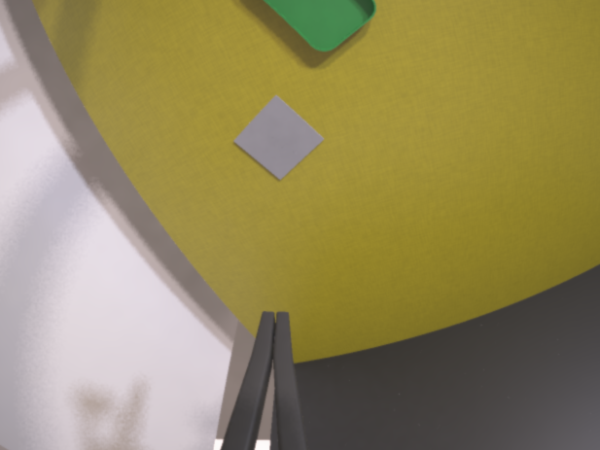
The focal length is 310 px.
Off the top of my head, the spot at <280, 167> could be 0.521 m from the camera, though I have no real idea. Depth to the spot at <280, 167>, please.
0.393 m

